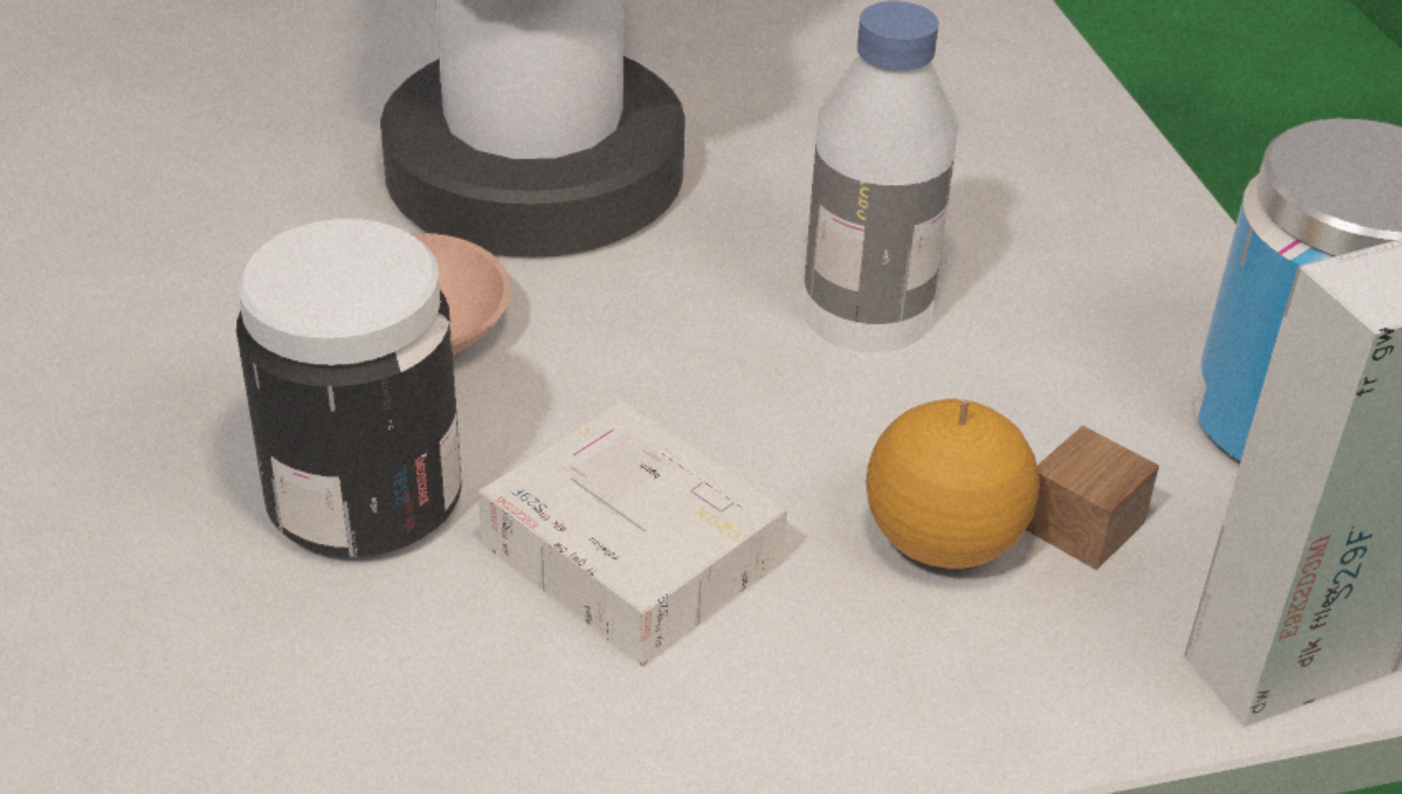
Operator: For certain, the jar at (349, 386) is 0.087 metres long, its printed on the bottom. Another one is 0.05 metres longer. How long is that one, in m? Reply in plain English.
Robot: That would be 0.137 metres.
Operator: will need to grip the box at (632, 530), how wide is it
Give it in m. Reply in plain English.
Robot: 0.065 metres wide.
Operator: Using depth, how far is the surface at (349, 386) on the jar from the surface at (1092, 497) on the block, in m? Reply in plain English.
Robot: It comes to 0.195 metres.
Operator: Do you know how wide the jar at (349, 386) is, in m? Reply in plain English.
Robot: 0.051 metres wide.
